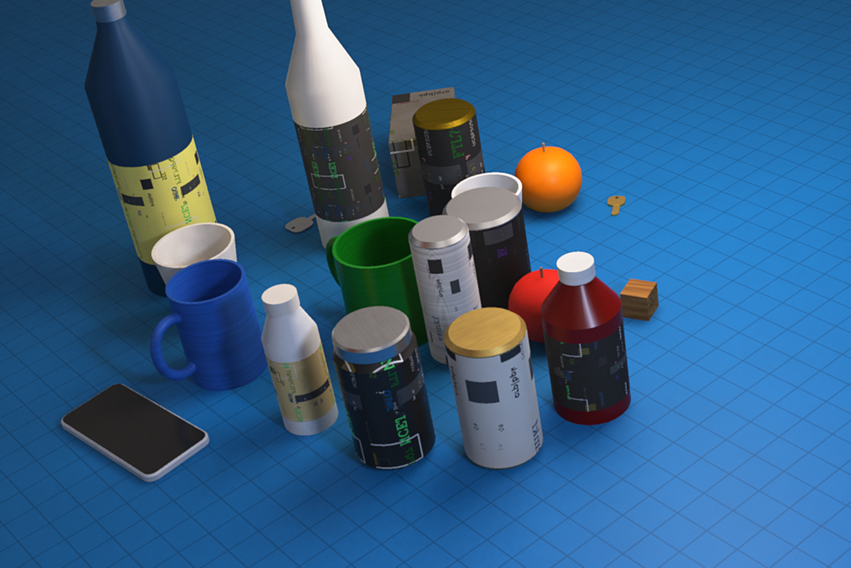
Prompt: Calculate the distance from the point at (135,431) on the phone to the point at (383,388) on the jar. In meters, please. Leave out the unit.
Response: 0.273

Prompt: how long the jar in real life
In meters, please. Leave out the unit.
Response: 0.137

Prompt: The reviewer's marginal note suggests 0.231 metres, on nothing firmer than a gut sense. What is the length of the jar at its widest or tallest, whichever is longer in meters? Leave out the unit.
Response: 0.137

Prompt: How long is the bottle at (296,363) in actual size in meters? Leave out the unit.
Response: 0.139

